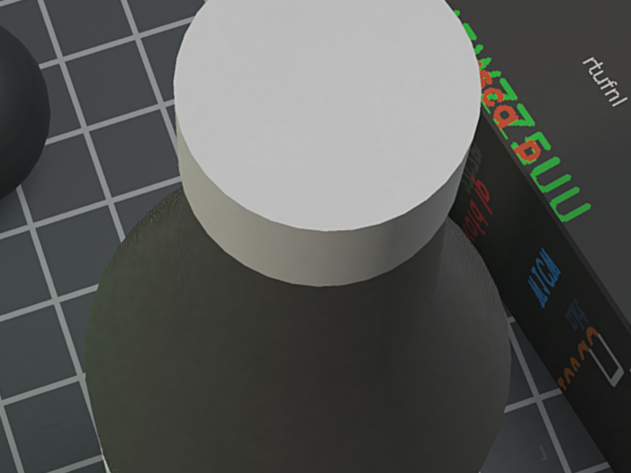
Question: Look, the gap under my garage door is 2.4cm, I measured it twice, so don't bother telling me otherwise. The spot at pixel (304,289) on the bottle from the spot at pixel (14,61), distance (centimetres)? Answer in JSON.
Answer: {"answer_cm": 21.1}

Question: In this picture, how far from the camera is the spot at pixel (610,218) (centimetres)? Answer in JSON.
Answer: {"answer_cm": 37.5}

